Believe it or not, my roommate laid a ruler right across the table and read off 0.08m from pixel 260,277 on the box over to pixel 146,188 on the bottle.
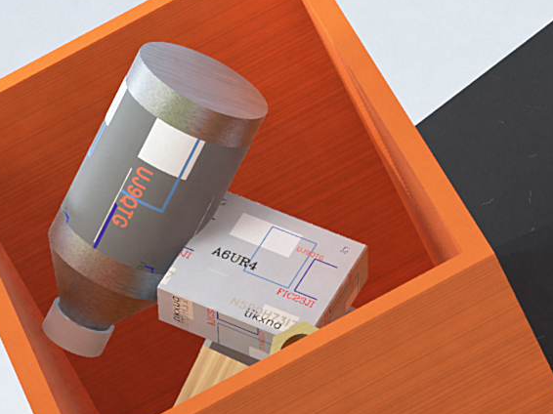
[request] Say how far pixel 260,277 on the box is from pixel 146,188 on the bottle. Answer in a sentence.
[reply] The 3D distance between pixel 260,277 on the box and pixel 146,188 on the bottle comes to 0.08m.
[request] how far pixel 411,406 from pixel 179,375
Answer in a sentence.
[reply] As the crow flies, pixel 411,406 to pixel 179,375 is 0.42m.
